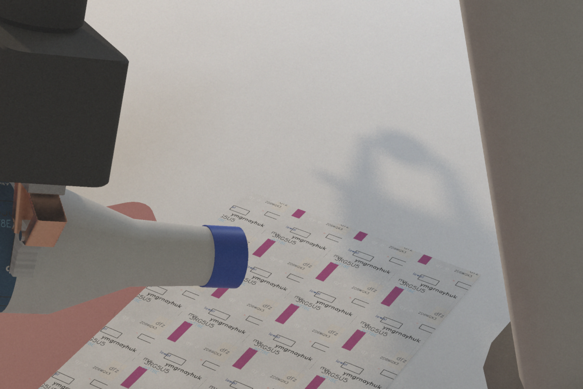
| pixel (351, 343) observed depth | 1.3 m. |
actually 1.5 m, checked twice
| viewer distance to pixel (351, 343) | 1.5 m. |
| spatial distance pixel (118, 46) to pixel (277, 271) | 0.4 m. |
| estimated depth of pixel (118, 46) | 1.9 m. |
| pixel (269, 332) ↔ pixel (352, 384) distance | 0.1 m. |
